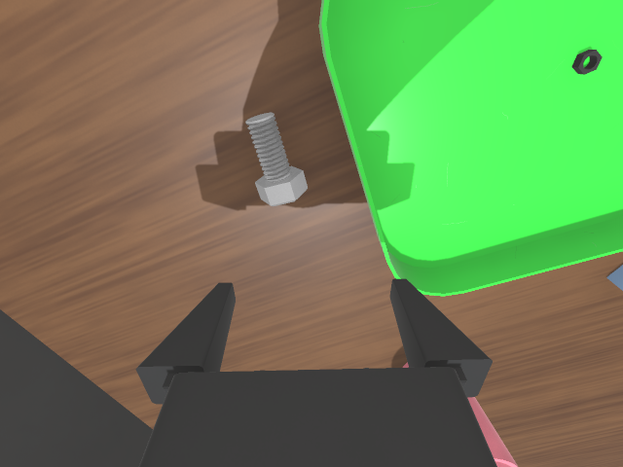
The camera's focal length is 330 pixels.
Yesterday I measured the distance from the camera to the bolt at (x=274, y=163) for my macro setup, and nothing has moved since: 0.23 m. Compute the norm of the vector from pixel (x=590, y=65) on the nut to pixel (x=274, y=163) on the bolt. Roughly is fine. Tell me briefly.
I get 0.22 m.
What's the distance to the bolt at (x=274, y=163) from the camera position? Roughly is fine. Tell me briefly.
It's 0.23 m away.
